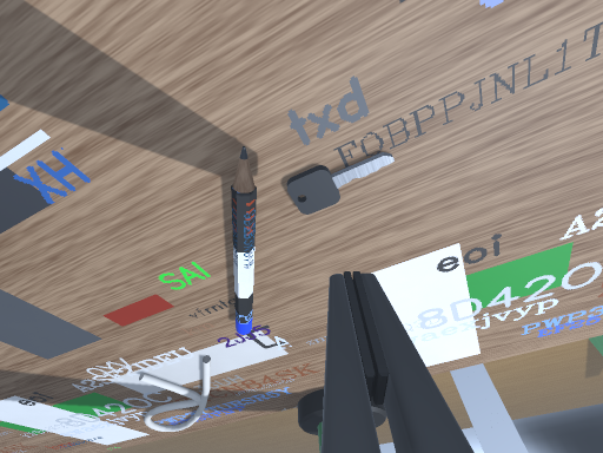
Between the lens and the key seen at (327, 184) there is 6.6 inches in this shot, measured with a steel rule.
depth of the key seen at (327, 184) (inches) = 6.6
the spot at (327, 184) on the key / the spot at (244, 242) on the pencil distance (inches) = 2.5
